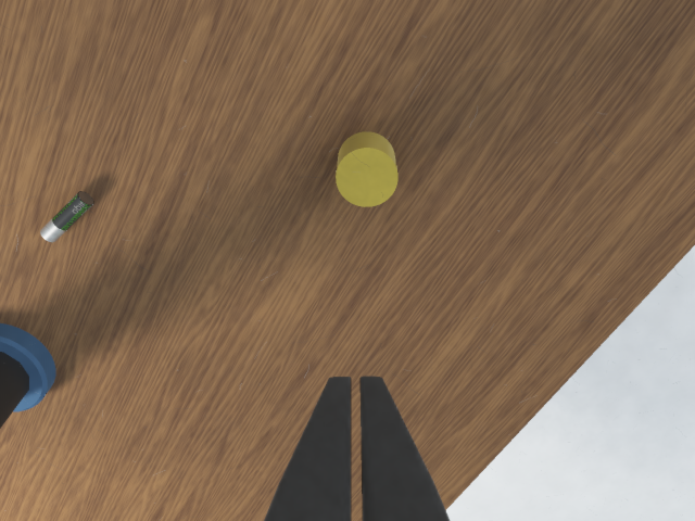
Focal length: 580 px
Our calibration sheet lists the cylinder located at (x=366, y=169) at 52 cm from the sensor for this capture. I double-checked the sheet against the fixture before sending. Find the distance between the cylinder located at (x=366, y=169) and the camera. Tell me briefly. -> The distance between the lens and the cylinder located at (x=366, y=169) is 52 cm.
